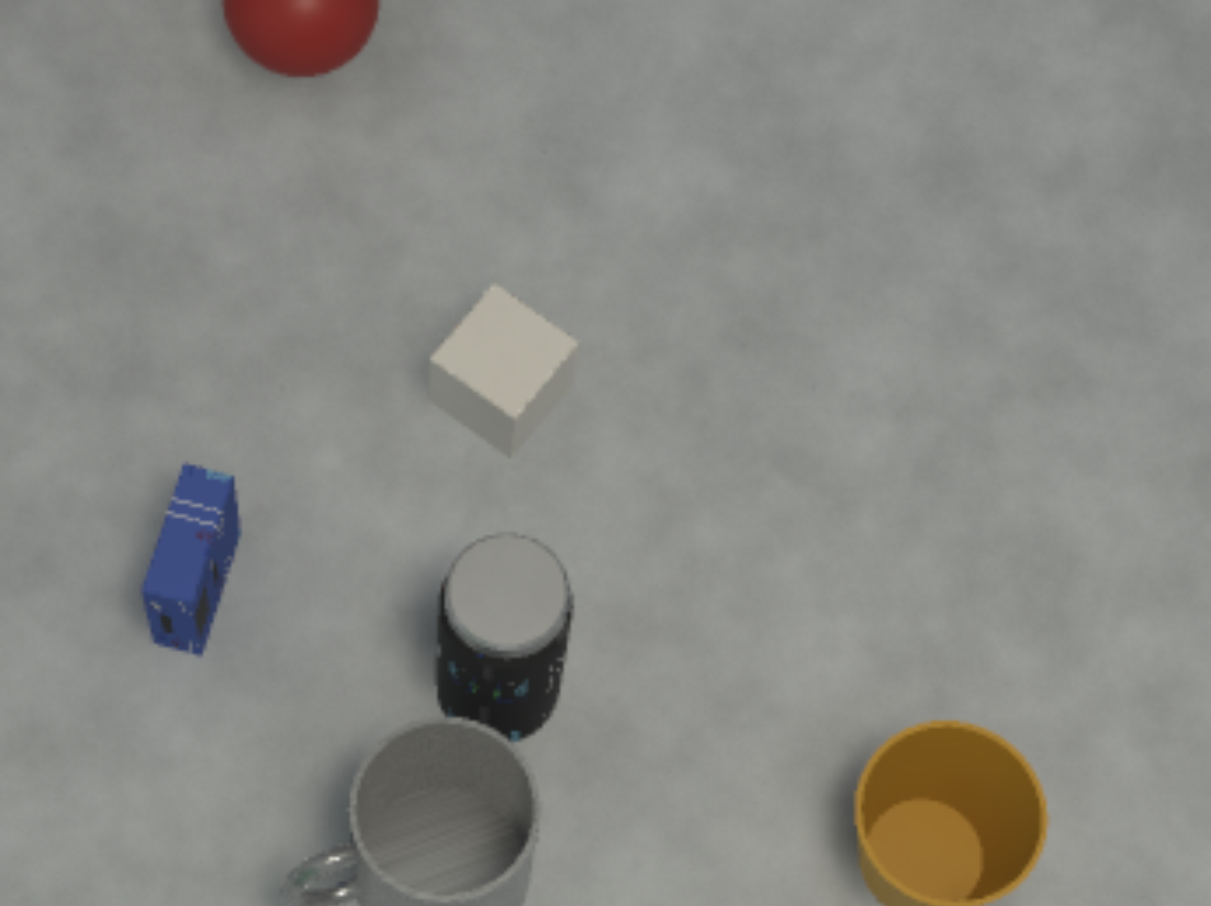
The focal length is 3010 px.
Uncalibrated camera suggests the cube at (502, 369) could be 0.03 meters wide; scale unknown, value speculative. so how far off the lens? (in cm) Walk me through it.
Real size: about 6.1 cm
Opposite edges: (453, 333), (551, 406)
Size in the image = sqrt((551 - 453)^2 + (406 - 333)^2) = 122 px
Depth = focal length * real size / size in the image = 3010 * 6.1 / 122 = 150.5 cm
